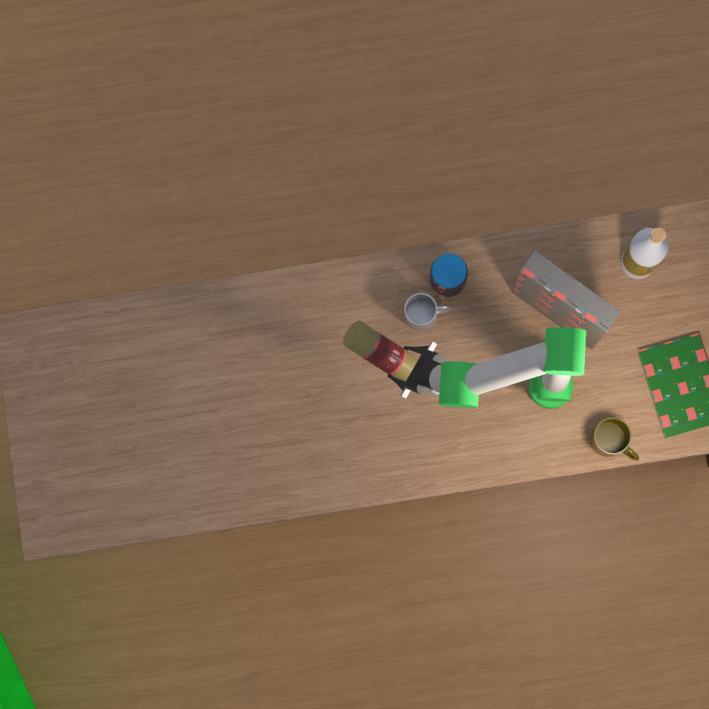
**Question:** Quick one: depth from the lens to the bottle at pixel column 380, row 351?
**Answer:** 3 m

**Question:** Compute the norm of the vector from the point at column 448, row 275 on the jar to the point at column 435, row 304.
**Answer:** 0.07 m

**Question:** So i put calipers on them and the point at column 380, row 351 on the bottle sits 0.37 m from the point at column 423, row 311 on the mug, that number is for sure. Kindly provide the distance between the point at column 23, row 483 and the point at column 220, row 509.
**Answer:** 0.43 m

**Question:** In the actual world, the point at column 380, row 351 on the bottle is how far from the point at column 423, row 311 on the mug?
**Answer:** 0.37 m

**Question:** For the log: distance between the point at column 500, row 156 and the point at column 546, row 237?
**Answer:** 0.94 m

